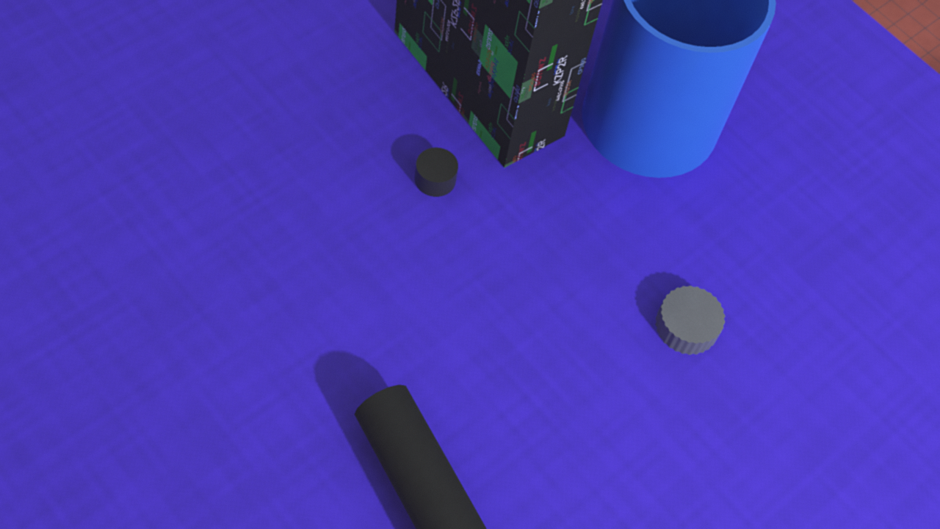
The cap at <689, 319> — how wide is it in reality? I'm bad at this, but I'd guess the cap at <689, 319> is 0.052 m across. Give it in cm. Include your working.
Distance ≈ 56.6 cm
Opposite edges: (662, 303), (717, 336)
Size in the image = √((717 − 662)² + (336 − 303)²) = 64 px
Focal length ≈ 1270 px
Real size = distance × size in the image / focal length = 56.6 × 64 / 1270 = 2.9 cm
